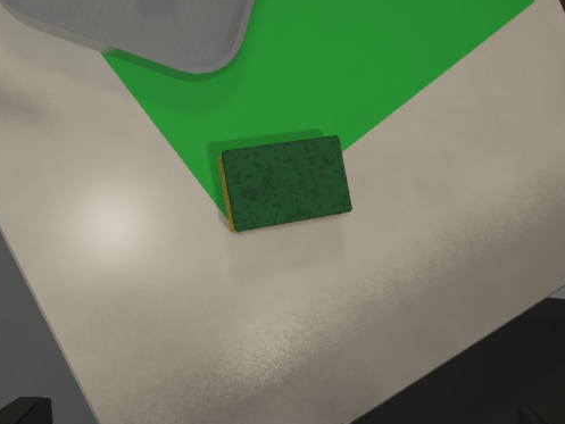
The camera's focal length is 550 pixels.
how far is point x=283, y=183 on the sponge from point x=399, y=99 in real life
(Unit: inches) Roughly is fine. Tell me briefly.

Approximately 5 inches.

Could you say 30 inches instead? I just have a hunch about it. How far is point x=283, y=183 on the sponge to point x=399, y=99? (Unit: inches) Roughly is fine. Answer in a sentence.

It's about 5 inches.

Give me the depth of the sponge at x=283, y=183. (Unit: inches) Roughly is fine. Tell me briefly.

Estimated at 16 inches.

